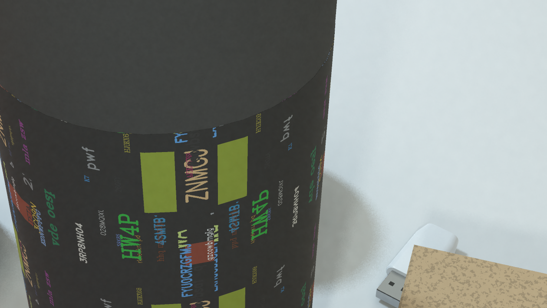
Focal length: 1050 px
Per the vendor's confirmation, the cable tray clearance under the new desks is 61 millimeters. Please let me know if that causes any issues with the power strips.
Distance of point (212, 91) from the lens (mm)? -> Approximately 225 millimeters.
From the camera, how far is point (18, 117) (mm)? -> Approximately 242 millimeters.
